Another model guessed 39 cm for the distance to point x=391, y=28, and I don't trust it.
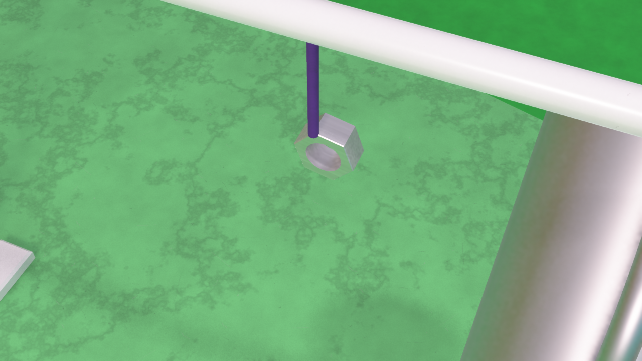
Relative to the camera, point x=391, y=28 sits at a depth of 22 cm.
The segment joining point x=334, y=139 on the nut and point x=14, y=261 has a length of 43 cm.
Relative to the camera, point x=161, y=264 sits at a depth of 64 cm.
